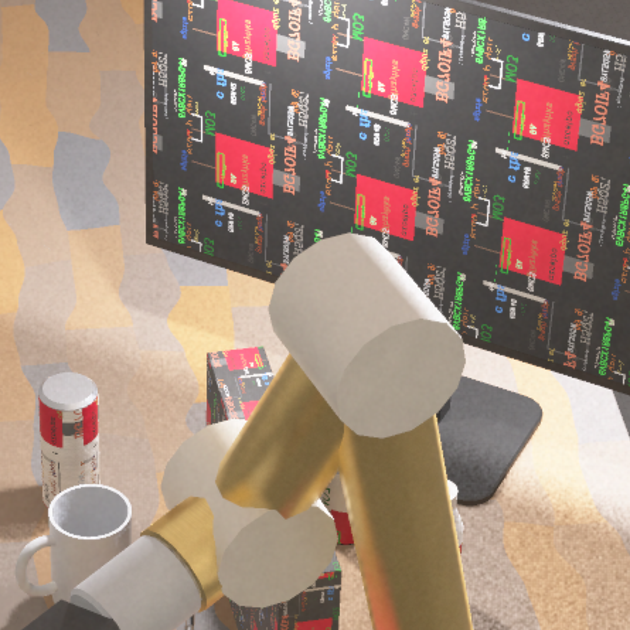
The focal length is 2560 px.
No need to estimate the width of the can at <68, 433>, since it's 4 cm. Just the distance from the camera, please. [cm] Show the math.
Physical size ≈ 4.0 cm (your figure)
Edge pixels: (41, 441), (98, 439)
Size in the image = √((98 - 41)² + (441 - 439)²) = 57 px
Depth = focal length · physical size / size in the image = 2560 · 4.0 / 57 = 179.6 cm
